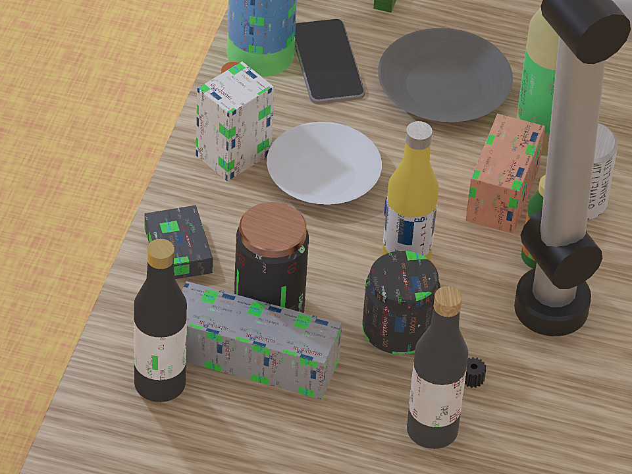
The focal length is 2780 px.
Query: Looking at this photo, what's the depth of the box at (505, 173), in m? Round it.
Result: roughly 3.4 meters
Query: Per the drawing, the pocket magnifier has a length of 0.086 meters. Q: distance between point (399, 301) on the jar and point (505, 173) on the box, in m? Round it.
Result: roughly 0.3 meters
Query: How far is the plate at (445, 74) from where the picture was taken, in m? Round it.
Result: roughly 3.6 meters
